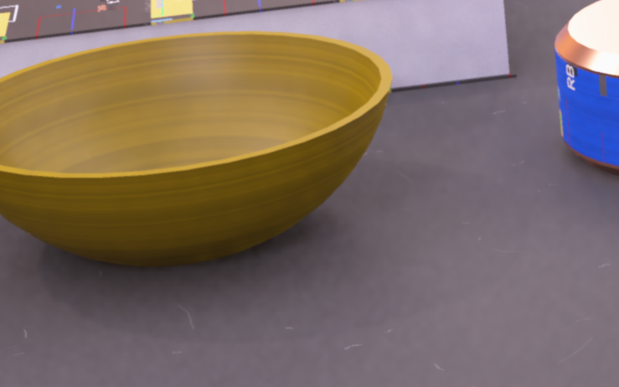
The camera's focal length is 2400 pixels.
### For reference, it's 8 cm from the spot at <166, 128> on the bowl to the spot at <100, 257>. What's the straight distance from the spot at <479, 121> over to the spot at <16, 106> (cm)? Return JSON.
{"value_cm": 13.8}

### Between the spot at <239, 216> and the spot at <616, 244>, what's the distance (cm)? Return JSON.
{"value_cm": 9.5}

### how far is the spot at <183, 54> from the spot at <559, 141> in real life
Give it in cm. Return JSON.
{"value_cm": 11.1}

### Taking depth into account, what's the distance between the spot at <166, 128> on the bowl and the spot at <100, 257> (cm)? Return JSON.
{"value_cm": 8}

